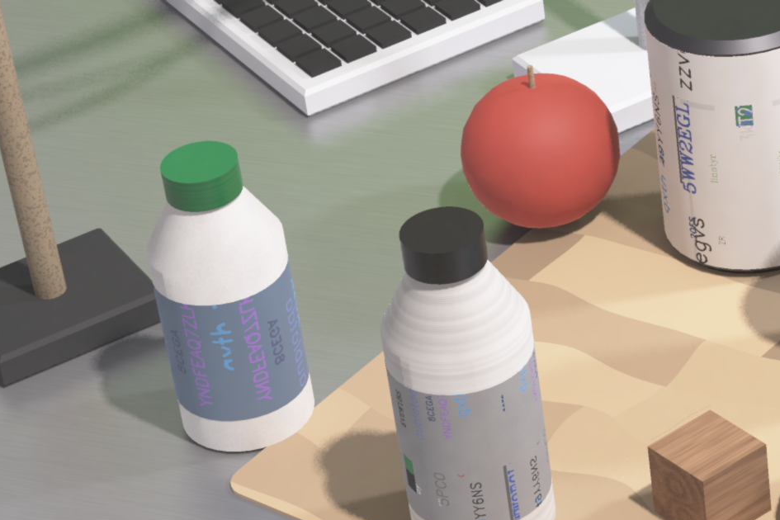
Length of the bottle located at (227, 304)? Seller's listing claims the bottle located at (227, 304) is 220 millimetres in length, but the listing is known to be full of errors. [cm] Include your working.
Depth ≈ 116.5 cm
Edge pixels: (194, 142), (256, 448)
Apparent size = √((256 - 194)² + (448 - 142)²) = 312 px
Focal length ≈ 3010 px
Physical size = depth · apparent size / focal length = 116.5 · 312 / 3010 = 12.1 cm
